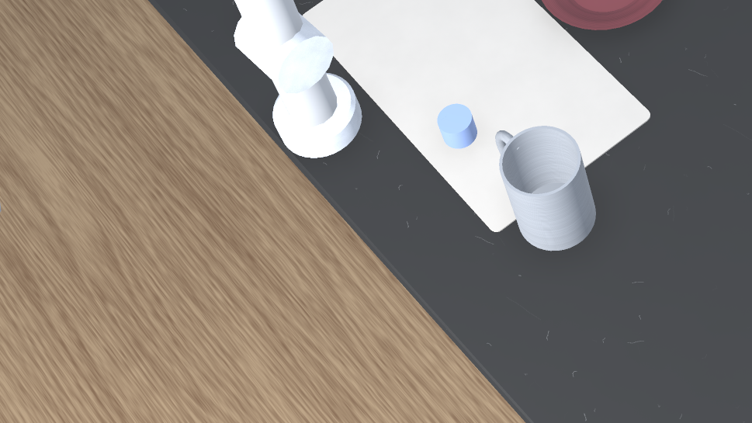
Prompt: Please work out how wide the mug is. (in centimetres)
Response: about 8 centimetres

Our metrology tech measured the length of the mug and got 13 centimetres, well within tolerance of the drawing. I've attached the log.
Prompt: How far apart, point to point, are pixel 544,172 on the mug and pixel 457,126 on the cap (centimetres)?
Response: about 11 centimetres

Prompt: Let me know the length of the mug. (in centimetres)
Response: 13 centimetres

